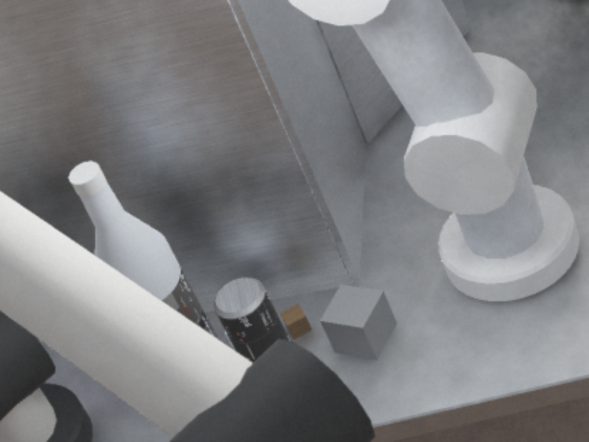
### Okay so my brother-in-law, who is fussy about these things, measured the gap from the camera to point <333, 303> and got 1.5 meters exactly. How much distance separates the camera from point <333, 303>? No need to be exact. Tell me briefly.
According to the information above, 1.5 meters.

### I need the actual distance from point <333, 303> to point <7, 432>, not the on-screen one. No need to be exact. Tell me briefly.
I get 0.3 meters.

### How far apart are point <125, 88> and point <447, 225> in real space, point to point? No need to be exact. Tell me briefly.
It comes to 0.3 meters.

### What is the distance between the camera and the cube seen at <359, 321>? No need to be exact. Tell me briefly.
It's 1.5 meters away.

